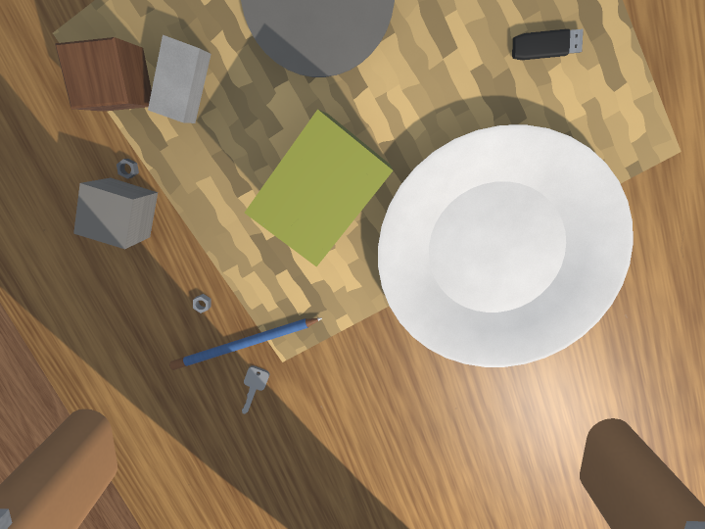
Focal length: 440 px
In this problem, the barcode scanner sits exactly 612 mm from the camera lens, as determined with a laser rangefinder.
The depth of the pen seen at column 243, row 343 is 371 mm.
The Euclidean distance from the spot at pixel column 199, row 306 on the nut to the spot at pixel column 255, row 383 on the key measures 83 mm.
